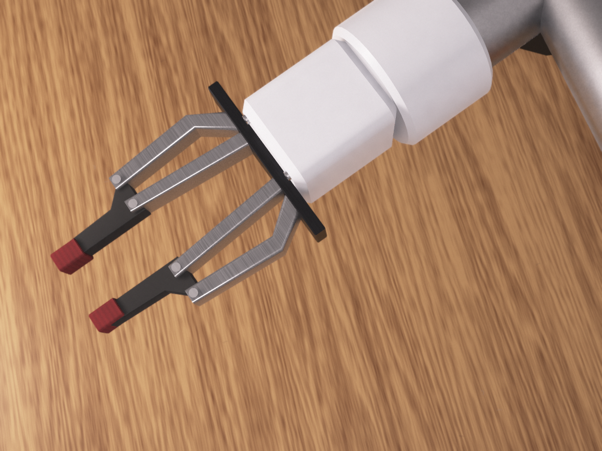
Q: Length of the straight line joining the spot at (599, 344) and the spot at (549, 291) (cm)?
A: 5.4cm
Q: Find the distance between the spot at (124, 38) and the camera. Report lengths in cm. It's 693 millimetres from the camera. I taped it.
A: 69.3cm
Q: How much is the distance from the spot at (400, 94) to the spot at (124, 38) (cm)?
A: 40.5cm
